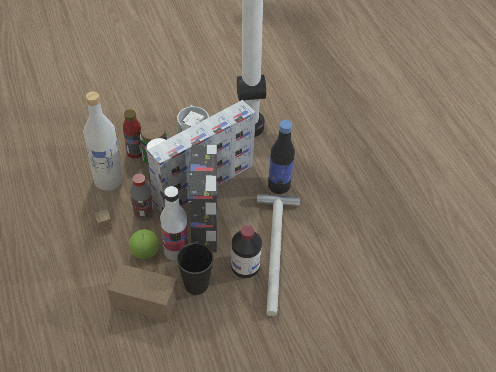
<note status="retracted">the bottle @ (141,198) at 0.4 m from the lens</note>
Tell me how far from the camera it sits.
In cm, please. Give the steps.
Physical span: about 5.0 cm
Edge pixels: (131, 198), (151, 195)
Span in the image = sqrt((151 - 131)^2 + (198 - 195)^2) = 20 px
Focal length: about 680 px
Distance = focal length * physical span / span in the image = 680 * 5.0 / 20 = 170.0 cm
